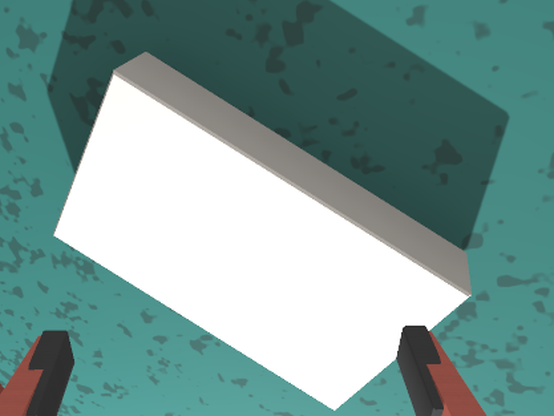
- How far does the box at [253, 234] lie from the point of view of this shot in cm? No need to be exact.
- 16 cm.
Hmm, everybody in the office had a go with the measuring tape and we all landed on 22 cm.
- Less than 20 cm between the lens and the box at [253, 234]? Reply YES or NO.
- NO.
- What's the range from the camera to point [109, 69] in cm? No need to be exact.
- 23 cm.
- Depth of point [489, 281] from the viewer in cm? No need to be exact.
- 24 cm.
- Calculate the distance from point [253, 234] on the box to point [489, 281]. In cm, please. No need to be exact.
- 11 cm.
